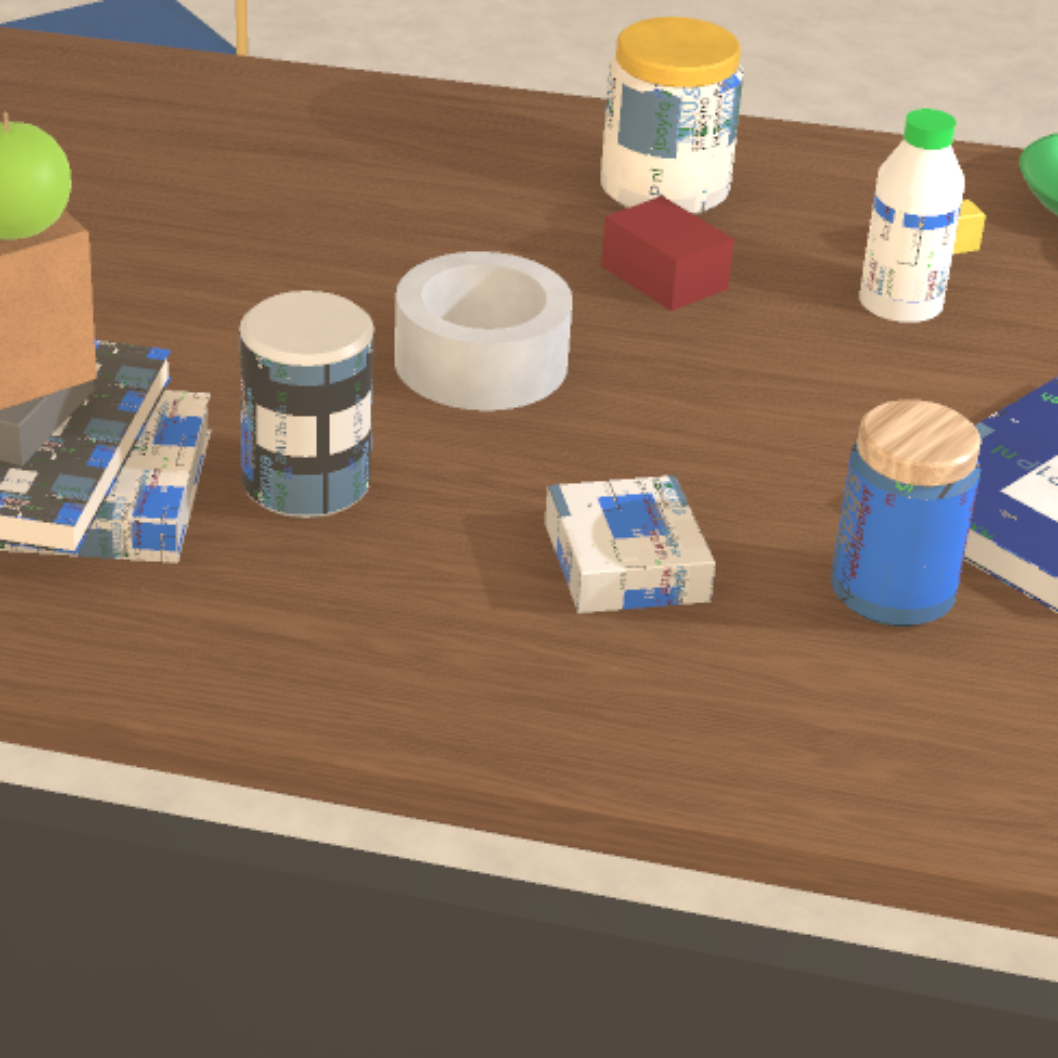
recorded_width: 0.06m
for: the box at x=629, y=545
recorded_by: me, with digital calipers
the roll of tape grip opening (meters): 0.08
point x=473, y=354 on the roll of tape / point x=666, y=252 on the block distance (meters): 0.14
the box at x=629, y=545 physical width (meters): 0.06
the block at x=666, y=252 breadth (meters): 0.05
